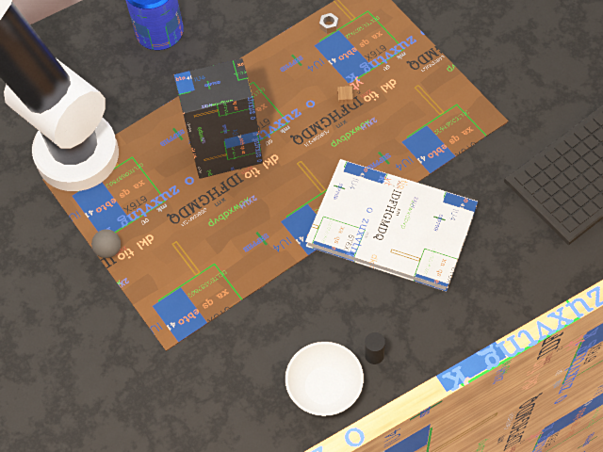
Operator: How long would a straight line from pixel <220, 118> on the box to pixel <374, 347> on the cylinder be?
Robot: 0.37 meters.
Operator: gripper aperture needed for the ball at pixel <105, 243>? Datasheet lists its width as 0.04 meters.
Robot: 0.04 meters.
